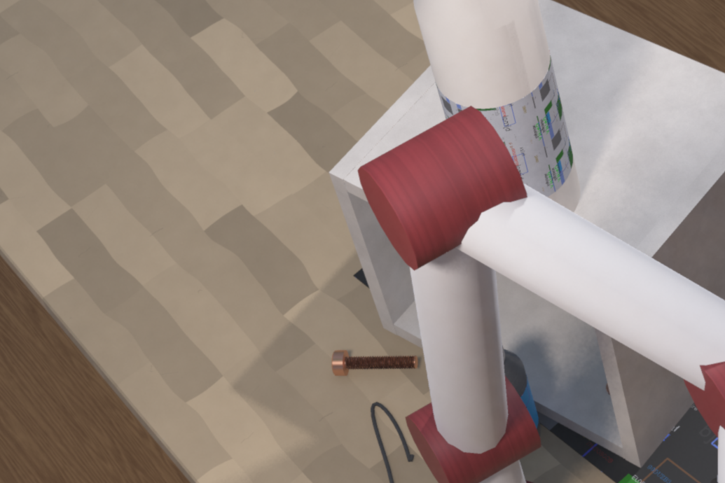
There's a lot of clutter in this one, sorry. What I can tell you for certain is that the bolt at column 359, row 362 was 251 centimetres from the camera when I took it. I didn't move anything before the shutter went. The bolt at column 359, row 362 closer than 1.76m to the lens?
No.
